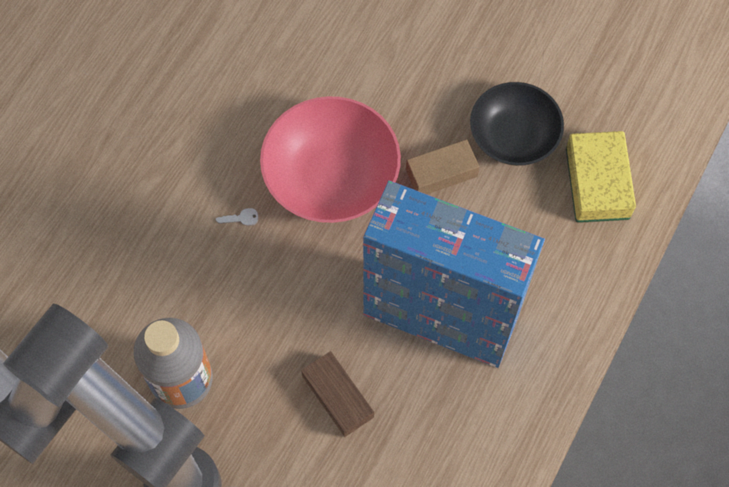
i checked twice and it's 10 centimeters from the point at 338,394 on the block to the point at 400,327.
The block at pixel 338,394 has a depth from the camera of 127 centimeters.
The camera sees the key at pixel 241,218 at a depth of 136 centimeters.
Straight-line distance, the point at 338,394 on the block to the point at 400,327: 10 centimeters.
